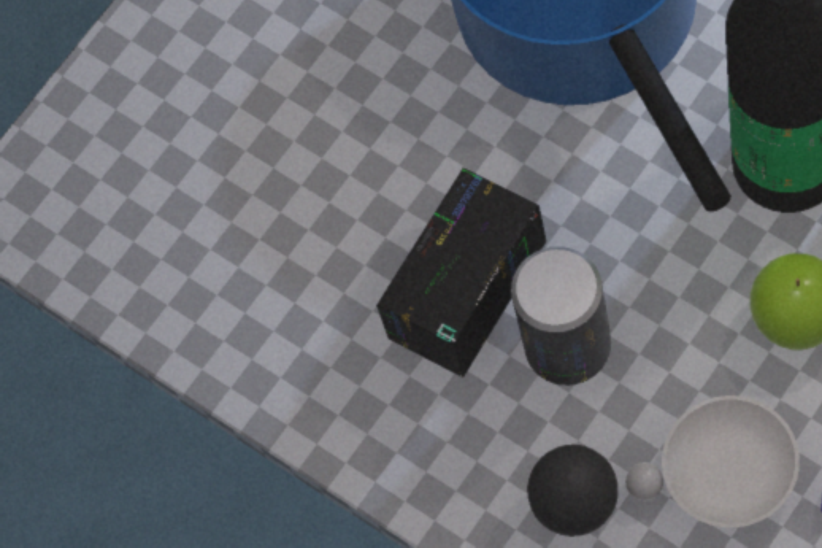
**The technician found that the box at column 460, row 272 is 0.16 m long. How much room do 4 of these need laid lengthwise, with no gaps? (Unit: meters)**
0.64 m

